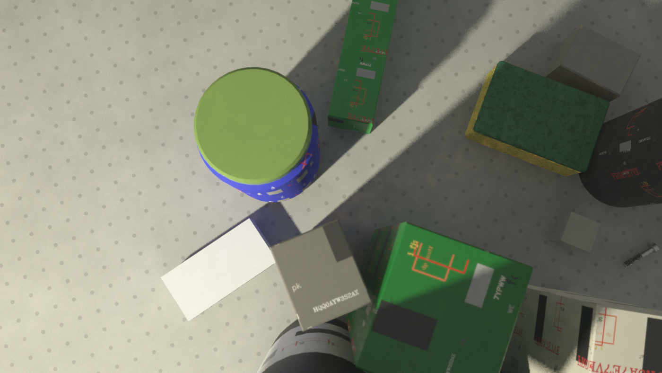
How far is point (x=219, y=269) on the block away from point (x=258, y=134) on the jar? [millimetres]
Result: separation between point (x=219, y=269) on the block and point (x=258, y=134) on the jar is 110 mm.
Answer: 110 mm
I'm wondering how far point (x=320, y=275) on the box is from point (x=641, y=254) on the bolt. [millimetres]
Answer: 239 mm
